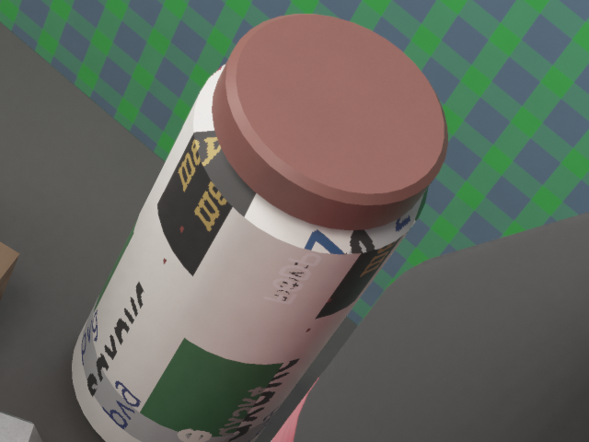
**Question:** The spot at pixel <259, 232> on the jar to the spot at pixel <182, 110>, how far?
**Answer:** About 66.2 centimetres.

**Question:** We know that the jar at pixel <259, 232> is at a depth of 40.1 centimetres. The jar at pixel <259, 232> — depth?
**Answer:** 40.1 centimetres from the camera.

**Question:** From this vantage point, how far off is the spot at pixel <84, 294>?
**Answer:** 53 centimetres from the camera.

